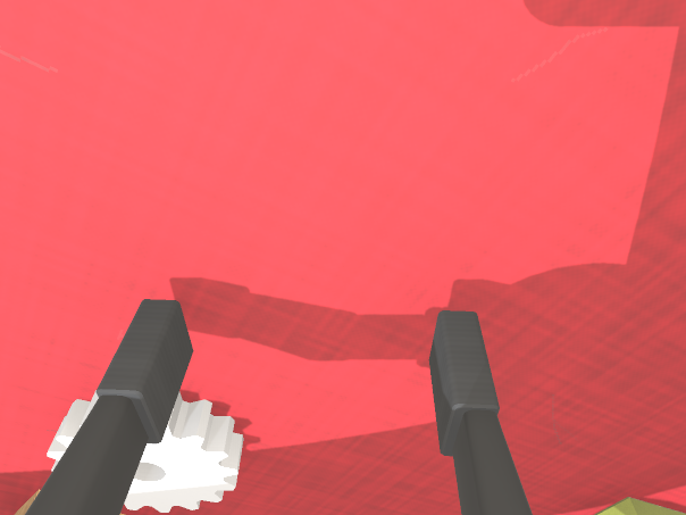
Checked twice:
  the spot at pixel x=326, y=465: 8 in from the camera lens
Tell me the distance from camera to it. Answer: 8 in
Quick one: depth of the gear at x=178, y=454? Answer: 7 in
